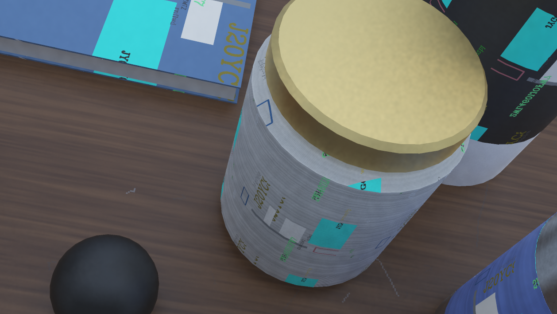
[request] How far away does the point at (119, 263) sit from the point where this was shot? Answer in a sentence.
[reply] Its depth is about 20.8 cm.
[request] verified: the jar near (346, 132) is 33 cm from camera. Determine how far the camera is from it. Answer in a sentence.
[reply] It's 33 cm.
